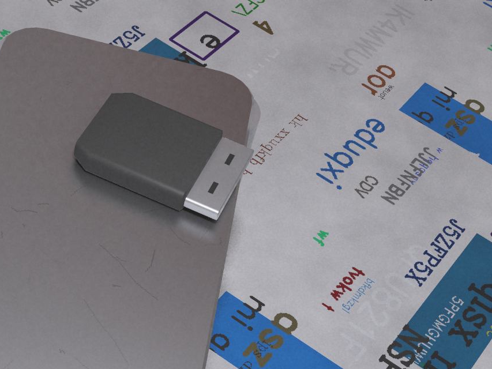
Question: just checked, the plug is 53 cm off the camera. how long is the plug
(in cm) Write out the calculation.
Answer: Distance from the camera ≈ 53.0 cm (as stated)
Endpoints: (90, 123), (235, 185)
Size in pixels = √((235 − 90)² + (185 − 123)²) = 158 px
Focal length ≈ 1250 px
Actual size = distance from the camera × size in pixels / focal length = 53.0 × 158 / 1250 = 6.7 cm
